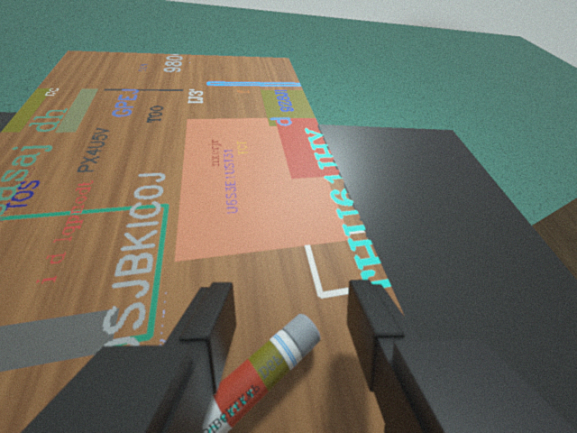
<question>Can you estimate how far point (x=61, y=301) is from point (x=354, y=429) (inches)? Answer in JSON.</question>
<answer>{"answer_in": 5.3}</answer>
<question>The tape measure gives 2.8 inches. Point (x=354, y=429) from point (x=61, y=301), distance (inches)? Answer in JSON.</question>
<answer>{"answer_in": 2.8}</answer>
